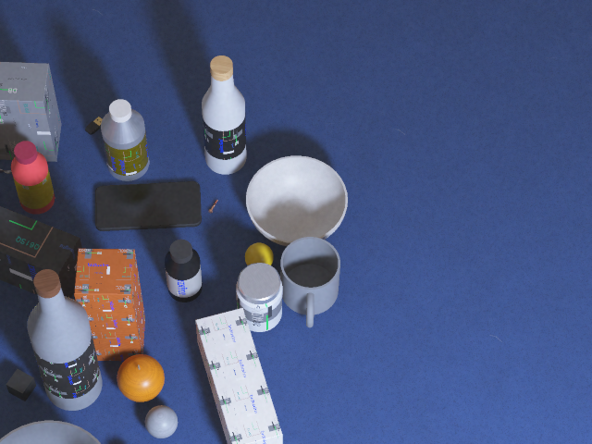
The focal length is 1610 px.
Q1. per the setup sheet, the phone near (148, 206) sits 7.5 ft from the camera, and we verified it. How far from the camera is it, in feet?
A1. 7.5 ft from the camera.

